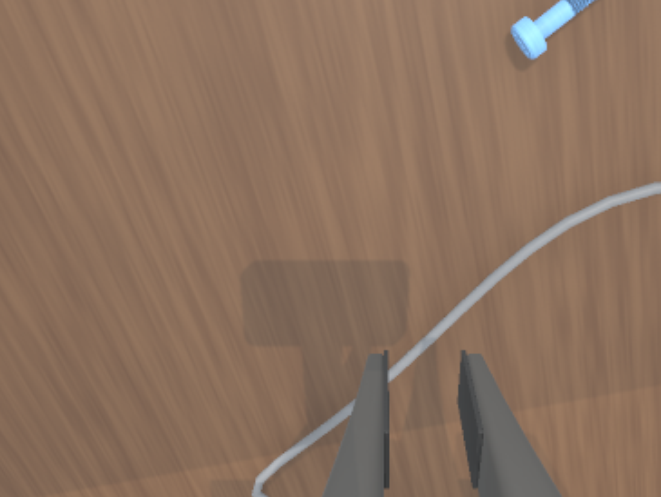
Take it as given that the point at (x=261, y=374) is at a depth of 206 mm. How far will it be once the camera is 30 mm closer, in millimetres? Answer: 176
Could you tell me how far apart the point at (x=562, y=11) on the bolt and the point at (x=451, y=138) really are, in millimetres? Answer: 47
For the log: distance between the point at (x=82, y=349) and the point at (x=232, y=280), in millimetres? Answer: 67
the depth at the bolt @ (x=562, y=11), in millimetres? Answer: 137
